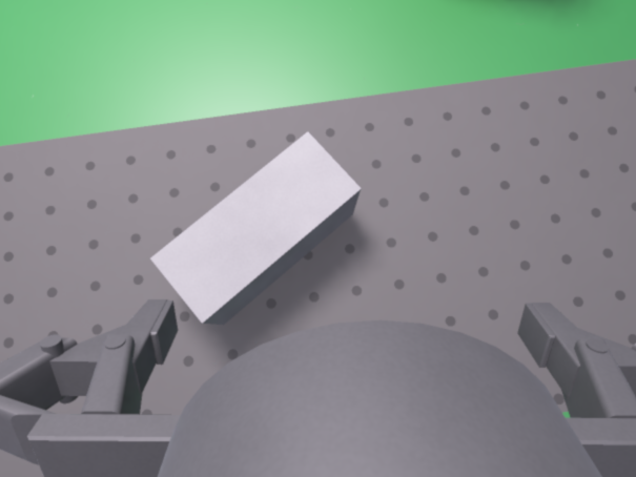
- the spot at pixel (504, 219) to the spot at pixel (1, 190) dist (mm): 312
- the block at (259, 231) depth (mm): 217
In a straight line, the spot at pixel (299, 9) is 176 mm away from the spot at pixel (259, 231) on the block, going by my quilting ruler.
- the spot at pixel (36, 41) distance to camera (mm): 296
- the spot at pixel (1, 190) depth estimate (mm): 273
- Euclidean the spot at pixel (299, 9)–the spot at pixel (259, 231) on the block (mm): 176
